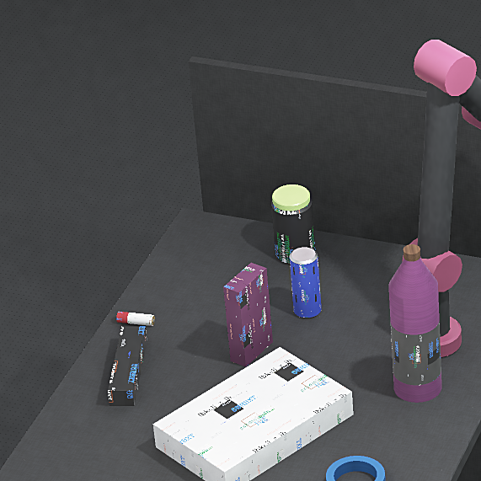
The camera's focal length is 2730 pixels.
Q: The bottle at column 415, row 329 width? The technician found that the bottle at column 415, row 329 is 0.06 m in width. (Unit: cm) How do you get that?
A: Actual span ≈ 6.0 cm (from the question)
There's nothing to calculate: the width is 6.0 cm.
